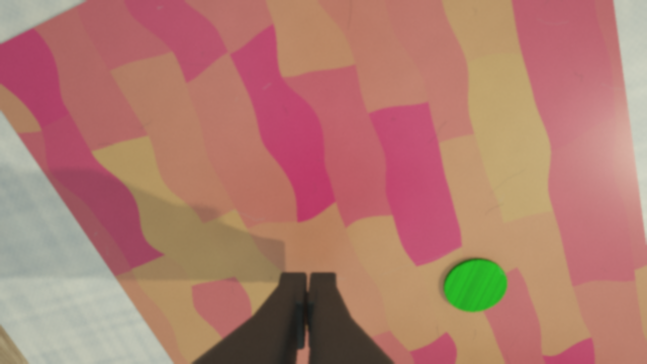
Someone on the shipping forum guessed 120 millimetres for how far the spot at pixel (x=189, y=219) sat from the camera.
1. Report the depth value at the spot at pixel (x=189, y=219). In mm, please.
155
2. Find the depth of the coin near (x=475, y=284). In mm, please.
159
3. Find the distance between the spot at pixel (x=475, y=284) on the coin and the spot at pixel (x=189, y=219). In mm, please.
120
